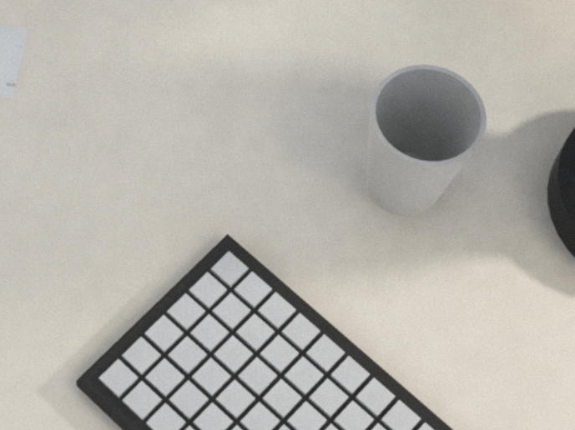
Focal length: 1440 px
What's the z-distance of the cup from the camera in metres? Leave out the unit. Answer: 0.897
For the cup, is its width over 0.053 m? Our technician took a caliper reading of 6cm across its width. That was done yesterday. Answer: Yes.
